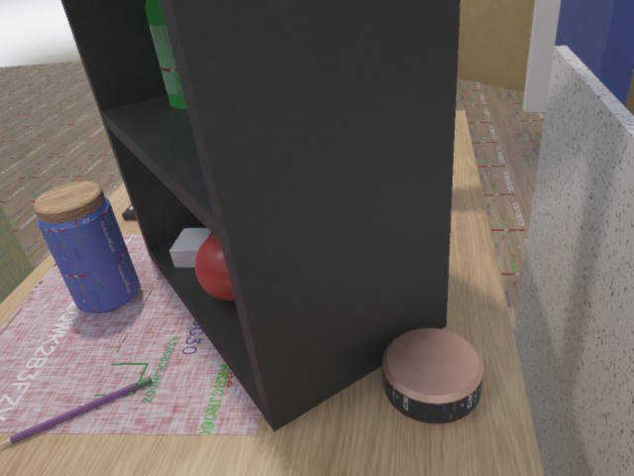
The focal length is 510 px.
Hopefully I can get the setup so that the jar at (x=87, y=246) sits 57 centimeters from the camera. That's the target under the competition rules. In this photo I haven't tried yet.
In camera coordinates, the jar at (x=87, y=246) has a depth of 54 centimeters.
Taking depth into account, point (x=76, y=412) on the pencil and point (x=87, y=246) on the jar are 17 centimeters apart.
